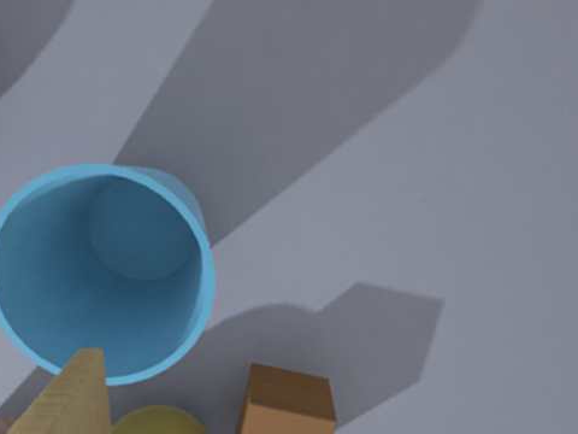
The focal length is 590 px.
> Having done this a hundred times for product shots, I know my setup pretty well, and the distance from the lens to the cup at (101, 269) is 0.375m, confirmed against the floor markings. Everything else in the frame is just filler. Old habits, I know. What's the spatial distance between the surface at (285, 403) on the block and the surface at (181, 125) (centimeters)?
18.5
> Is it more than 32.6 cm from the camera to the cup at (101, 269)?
Yes.
